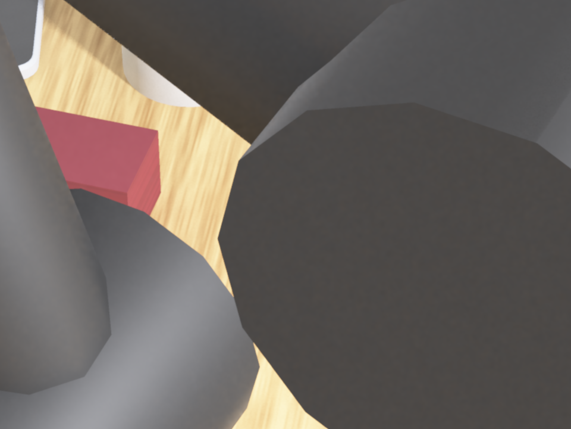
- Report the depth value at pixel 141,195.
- 87.2 centimeters
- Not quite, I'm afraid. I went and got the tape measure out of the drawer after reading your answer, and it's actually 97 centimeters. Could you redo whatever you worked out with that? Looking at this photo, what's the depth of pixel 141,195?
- 97 centimeters
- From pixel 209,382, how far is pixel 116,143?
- 28 centimeters
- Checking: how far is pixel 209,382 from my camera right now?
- 70.7 centimeters
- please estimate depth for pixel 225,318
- 71.4 centimeters
